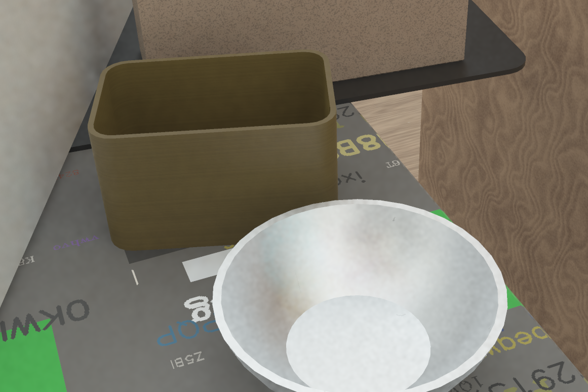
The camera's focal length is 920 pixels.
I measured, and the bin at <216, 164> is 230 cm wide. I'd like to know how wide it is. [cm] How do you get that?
230 cm can't be right, so I'll go by the picture.
Depth ≈ 36.6 cm
Opposite edges: (93, 158), (336, 142)
Size in pixels = √((336 - 93)² + (158 - 142)²) = 244 px
Physical size = depth · size in pixels / focal length = 36.6 · 244 / 920 = 9.7 cm
